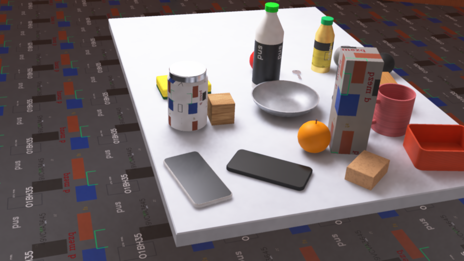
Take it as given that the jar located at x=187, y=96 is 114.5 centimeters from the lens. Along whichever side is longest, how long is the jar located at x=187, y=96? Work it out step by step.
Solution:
Distance = 114.5 cm (given)
Endpoints: (187, 61), (187, 131)
Size in the image = 131 - 61 = 70 px
Focal length ≈ 560 px
Actual size = distance × size in the image / focal length = 114.5 × 70 / 560 = 14.3 cm
